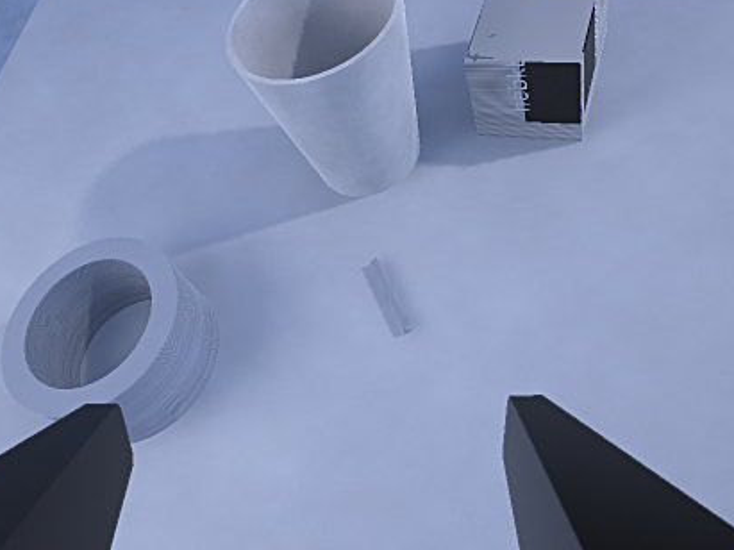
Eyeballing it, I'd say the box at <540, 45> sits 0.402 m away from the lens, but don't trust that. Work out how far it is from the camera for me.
Depth: 0.349 m.
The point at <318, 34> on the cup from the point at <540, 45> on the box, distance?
Just about 0.123 m.
